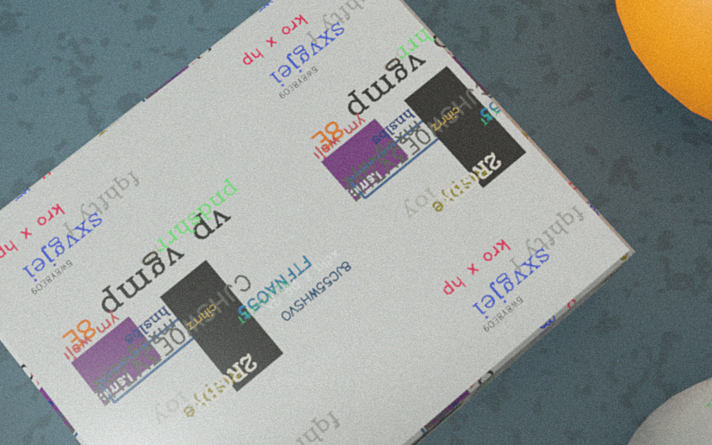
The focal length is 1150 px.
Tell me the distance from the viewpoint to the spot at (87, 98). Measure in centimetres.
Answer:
I'd say 22.7 centimeters.
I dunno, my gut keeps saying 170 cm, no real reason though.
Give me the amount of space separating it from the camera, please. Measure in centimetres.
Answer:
Somewhere near 22.7 centimeters.
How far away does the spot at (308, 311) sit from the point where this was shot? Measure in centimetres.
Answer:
Close to 18.7 centimeters.
